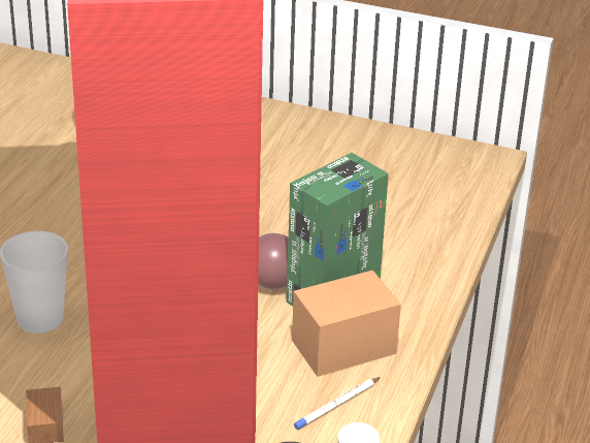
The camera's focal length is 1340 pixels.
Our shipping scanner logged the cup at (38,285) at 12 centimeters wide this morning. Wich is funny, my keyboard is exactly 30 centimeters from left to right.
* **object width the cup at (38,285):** 12 centimeters
